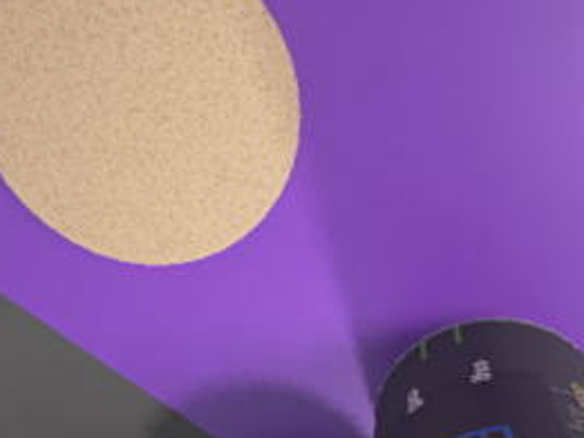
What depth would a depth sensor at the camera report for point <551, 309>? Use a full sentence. Relative to the camera, point <551, 309> sits at a depth of 17.7 cm.
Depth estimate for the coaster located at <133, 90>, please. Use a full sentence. The depth of the coaster located at <133, 90> is 17.6 cm.
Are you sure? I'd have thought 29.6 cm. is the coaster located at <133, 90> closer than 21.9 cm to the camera Yes
